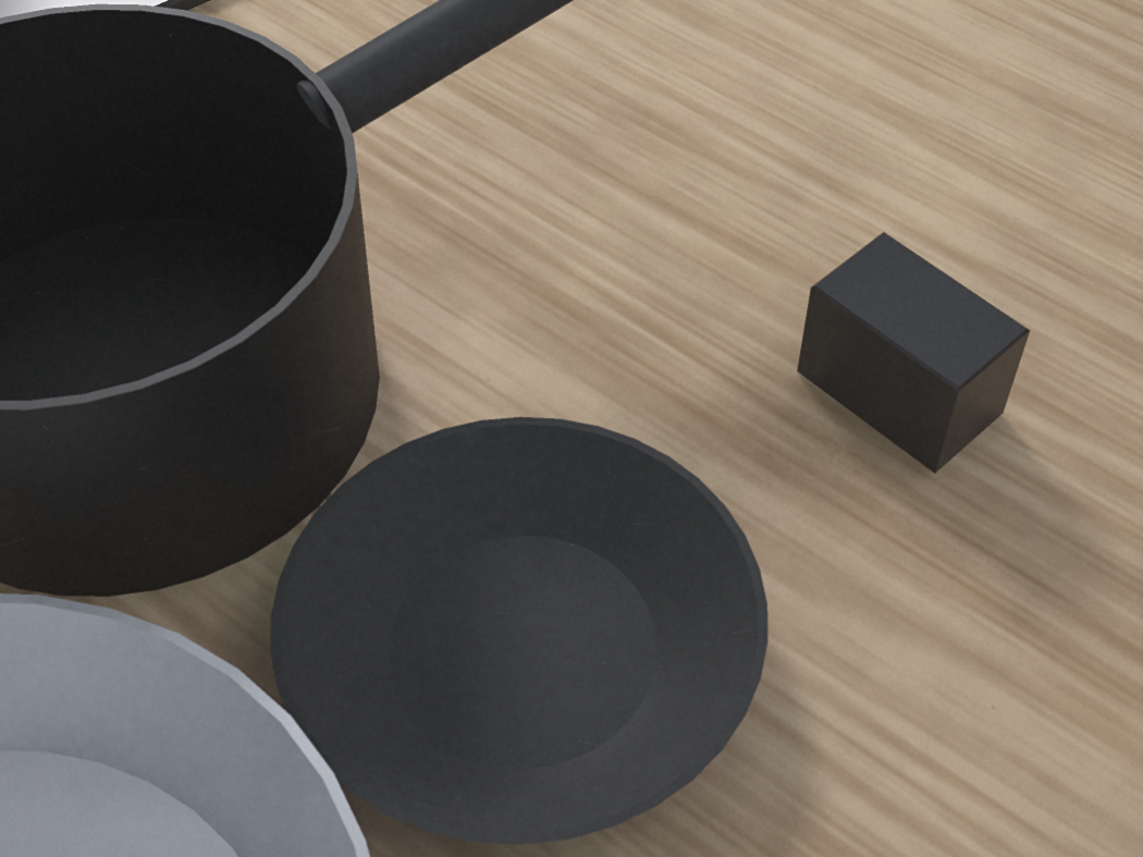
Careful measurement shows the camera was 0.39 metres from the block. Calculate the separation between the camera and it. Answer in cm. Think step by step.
Distance = 39.0 cm, as given
So the depth is 39.0 cm.
